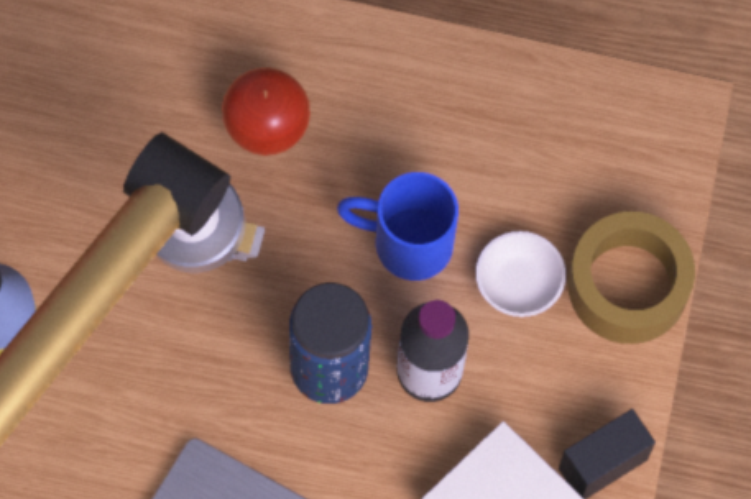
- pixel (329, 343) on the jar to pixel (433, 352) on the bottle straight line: 0.09 meters
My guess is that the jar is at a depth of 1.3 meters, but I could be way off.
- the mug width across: 0.08 meters
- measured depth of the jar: 2.32 meters
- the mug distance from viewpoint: 2.51 meters
